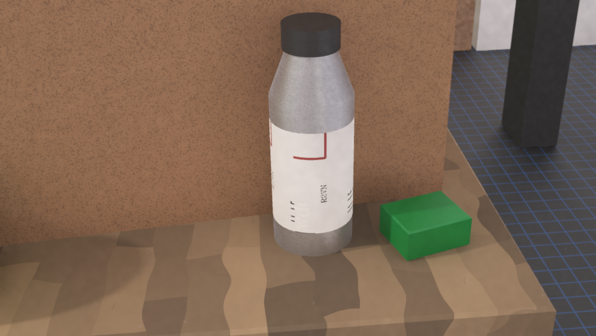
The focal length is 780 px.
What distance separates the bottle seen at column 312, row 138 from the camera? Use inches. around 15 in
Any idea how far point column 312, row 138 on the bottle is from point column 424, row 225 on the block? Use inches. around 3 in
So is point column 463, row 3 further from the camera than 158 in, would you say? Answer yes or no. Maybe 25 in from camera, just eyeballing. no
